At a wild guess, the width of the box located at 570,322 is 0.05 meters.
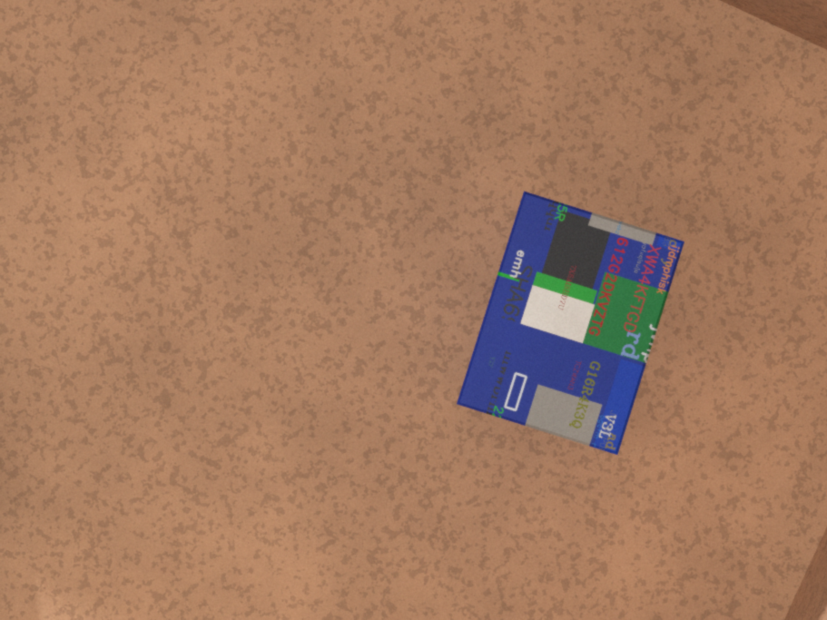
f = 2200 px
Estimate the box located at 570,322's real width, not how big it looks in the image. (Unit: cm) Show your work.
Distance from the camera ≈ 64.3 cm
Opposite edges: (491, 297), (650, 348)
Size in pixels = √((650 - 491)² + (348 - 297)²) = 167 px
Actual size = distance from the camera · size in pixels / focal length = 64.3 · 167 / 2200 = 4.9 cm
